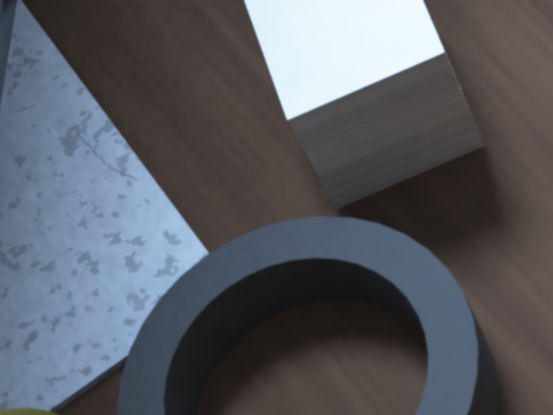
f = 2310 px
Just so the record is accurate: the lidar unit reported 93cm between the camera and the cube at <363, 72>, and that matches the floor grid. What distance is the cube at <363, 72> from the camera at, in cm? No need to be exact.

That's 93cm.

